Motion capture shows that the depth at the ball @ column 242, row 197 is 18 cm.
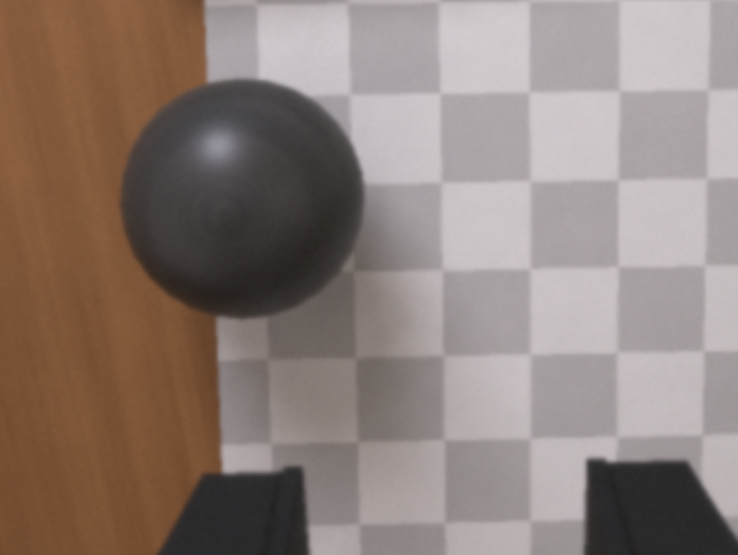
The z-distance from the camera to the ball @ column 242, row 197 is 18 cm.
